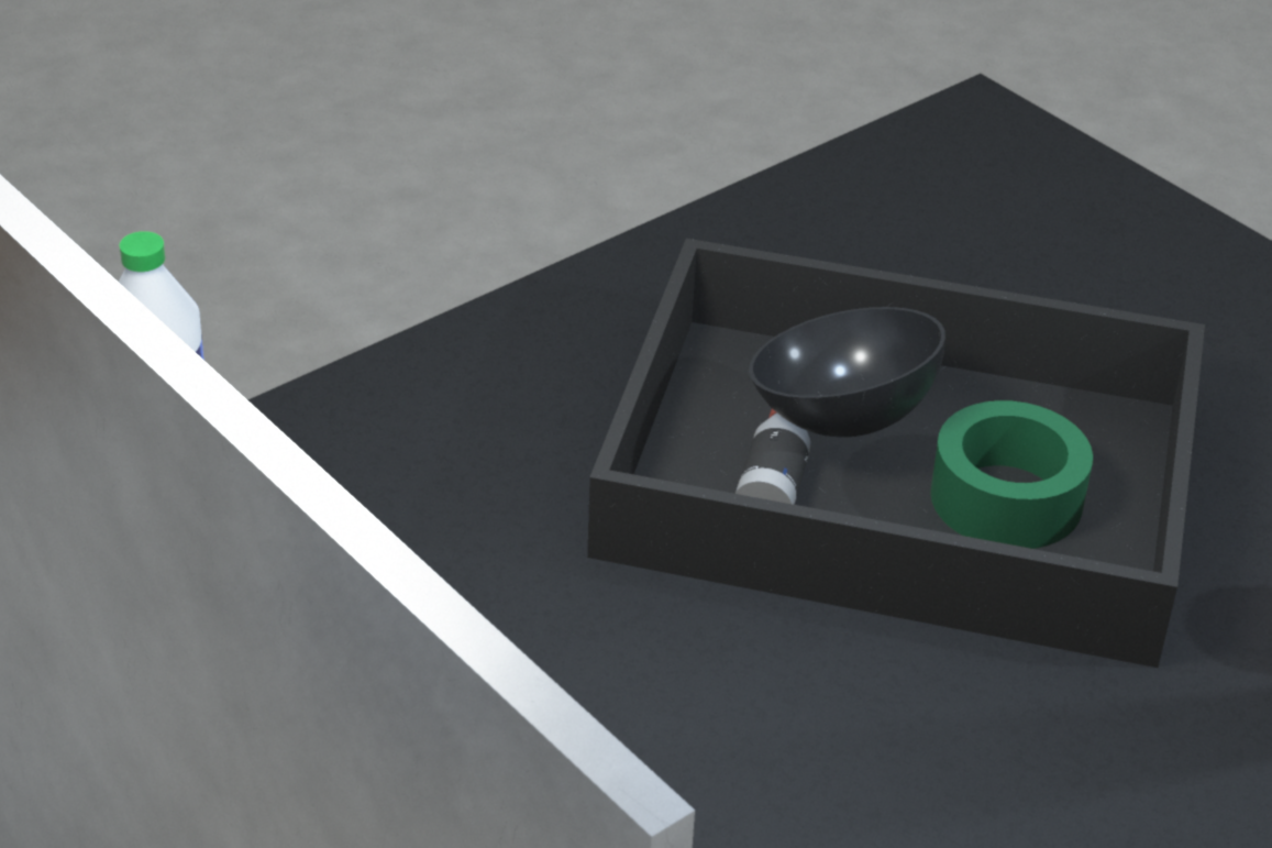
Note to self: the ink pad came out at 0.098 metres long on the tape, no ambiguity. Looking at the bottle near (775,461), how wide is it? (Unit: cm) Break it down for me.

Distance ≈ 175.6 cm
Edges: (749, 450), (805, 466)
Size in the image = √((805 − 749)² + (466 − 450)²) = 58 px
Focal length ≈ 2440 px
Actual size = distance × size in the image ÷ focal length = 175.6 × 58 ÷ 2440 = 4.2 cm
